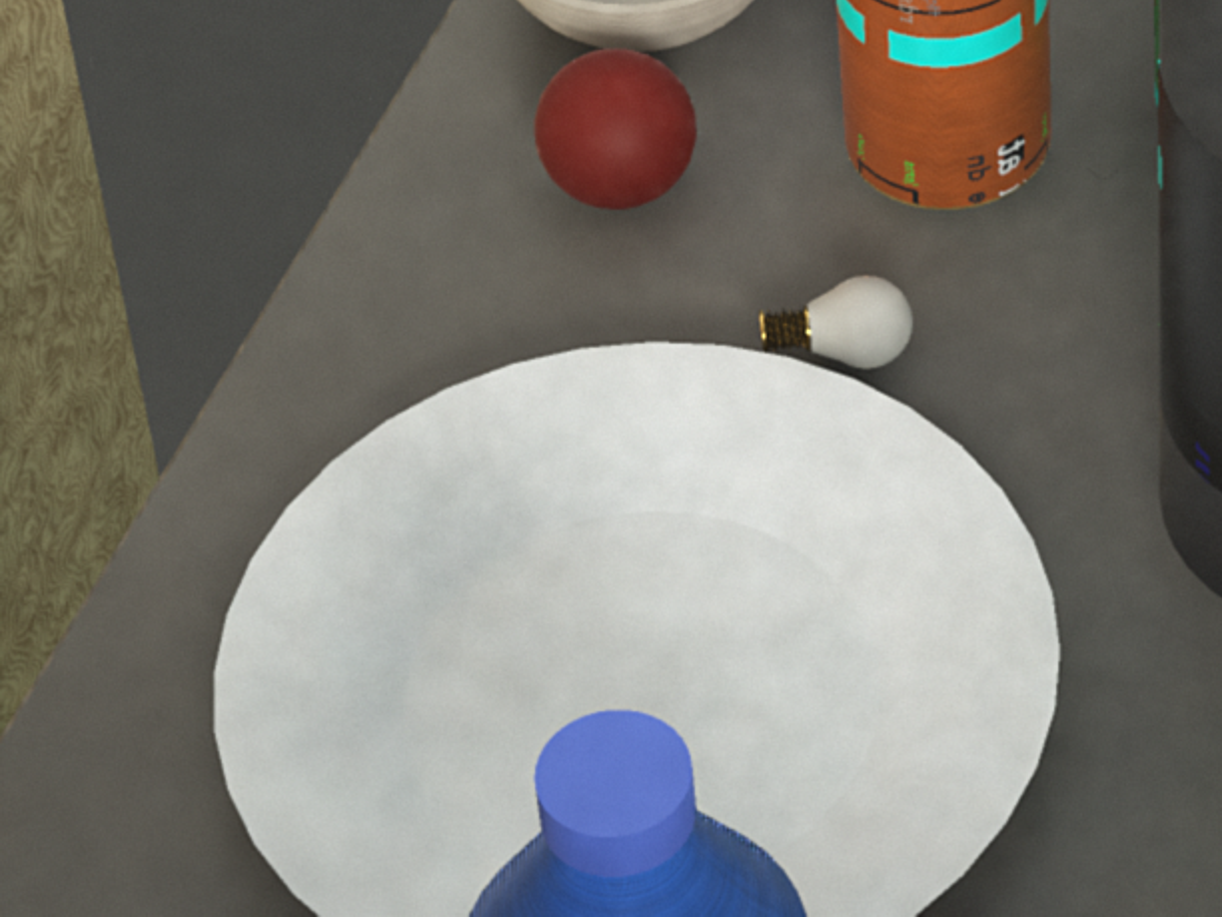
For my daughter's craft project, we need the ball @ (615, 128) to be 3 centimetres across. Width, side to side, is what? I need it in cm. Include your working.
Distance from the camera ≈ 142.8 cm
Endpoints: (536, 128), (695, 128)
Span in pixels = 695 - 536 = 159 px
Focal length ≈ 5700 px
Physical span = distance from the camera * span in pixels / focal length = 142.8 * 159 / 5700 = 4.0 cm
